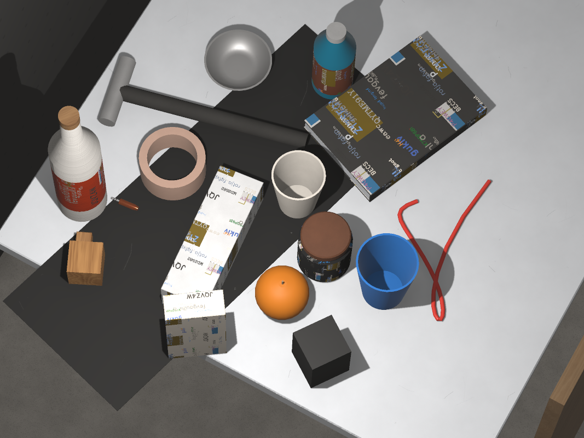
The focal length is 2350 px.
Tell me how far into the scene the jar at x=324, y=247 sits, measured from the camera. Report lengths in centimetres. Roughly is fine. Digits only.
345
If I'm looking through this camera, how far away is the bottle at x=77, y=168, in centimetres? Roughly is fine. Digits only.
338
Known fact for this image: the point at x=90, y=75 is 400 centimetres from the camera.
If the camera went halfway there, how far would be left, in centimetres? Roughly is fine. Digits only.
200
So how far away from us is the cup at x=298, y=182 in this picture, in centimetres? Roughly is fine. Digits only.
345
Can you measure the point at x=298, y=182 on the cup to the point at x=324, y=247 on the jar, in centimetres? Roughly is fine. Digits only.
16
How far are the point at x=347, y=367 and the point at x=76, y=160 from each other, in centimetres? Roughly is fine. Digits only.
48
